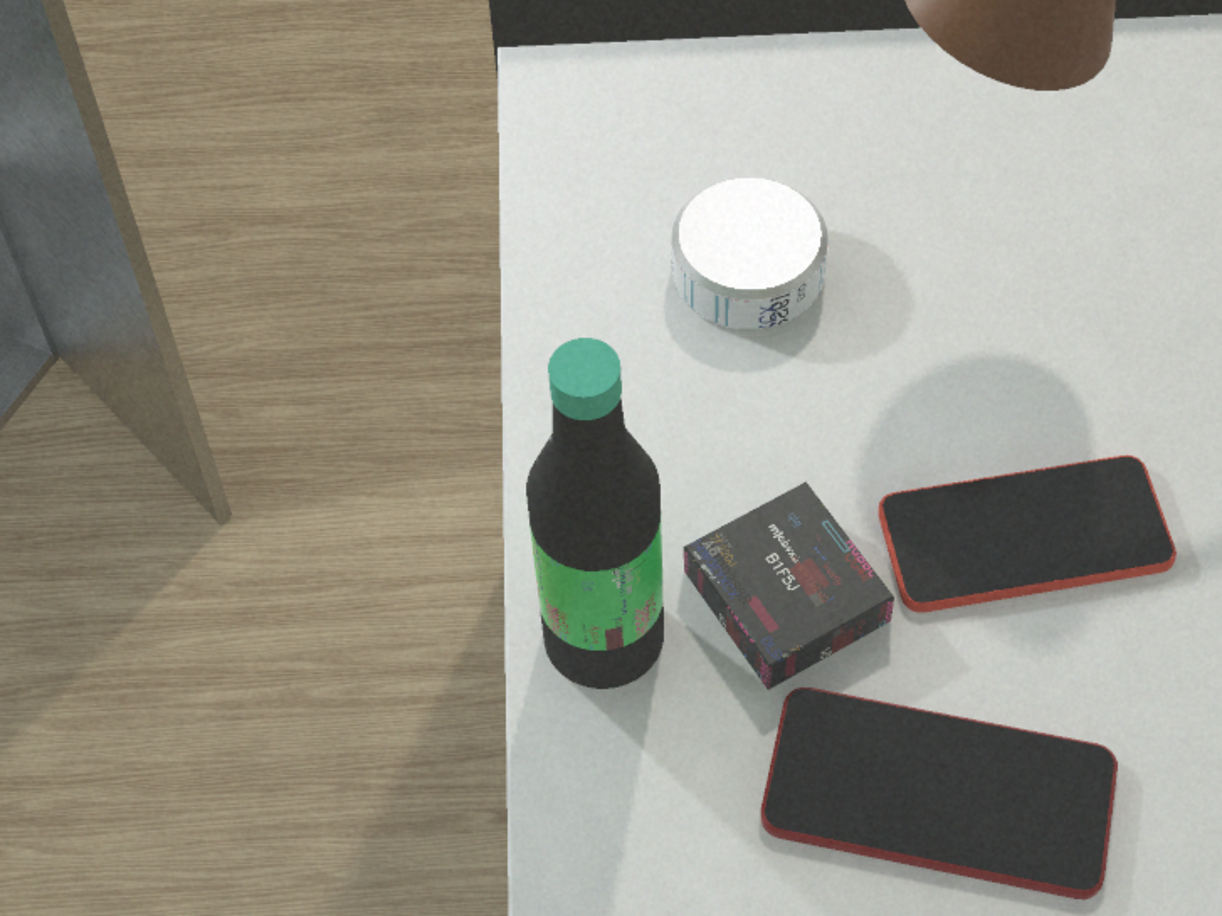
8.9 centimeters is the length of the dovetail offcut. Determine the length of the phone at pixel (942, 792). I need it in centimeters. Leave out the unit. 16
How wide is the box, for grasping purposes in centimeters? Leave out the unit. 8
